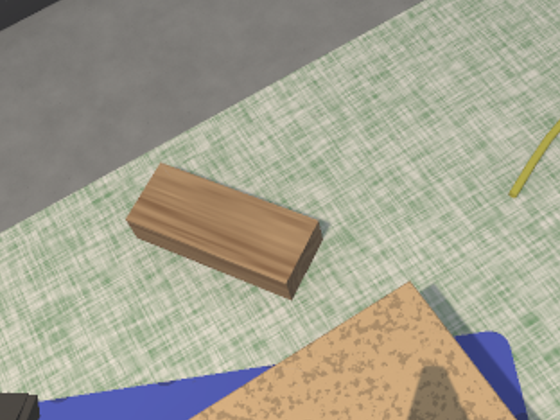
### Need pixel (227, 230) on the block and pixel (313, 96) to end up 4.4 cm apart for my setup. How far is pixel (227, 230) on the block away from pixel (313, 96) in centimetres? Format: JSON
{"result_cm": 11.1}

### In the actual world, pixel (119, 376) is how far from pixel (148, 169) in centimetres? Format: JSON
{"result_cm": 12.6}

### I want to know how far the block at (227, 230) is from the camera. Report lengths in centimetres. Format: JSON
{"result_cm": 47.6}

